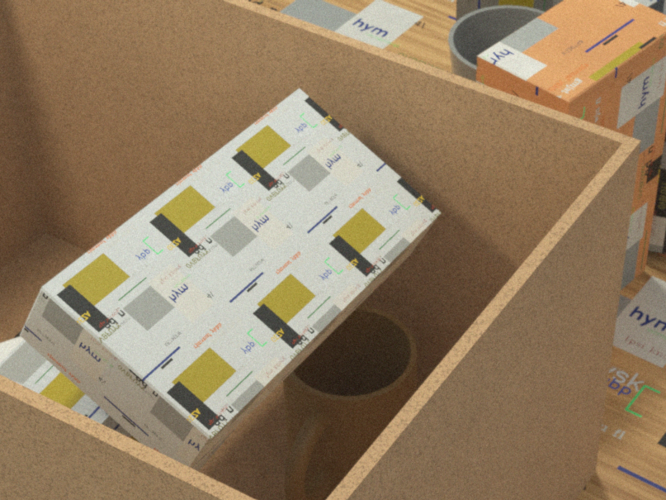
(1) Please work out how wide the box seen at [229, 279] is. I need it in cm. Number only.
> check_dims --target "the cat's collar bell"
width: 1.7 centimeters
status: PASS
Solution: 9.2
